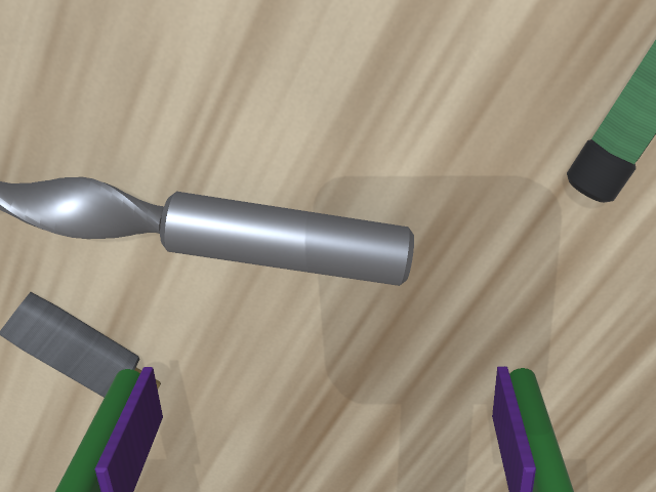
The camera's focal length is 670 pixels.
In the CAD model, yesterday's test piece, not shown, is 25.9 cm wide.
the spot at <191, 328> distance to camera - 14.9 cm
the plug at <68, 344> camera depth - 14.5 cm
